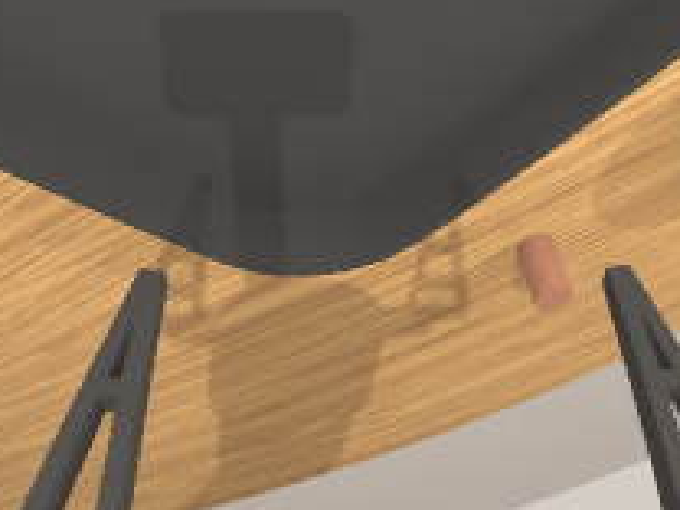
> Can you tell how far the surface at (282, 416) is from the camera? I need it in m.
0.498
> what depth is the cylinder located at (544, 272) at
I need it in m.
0.349
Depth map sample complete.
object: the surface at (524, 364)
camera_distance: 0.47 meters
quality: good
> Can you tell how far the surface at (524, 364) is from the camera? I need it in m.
0.47
